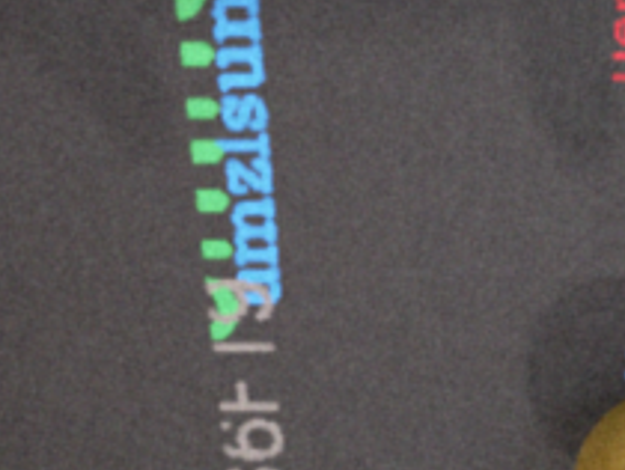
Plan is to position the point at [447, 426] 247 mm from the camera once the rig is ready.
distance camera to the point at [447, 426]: 177 mm
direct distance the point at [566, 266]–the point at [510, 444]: 42 mm
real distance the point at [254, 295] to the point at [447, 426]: 49 mm
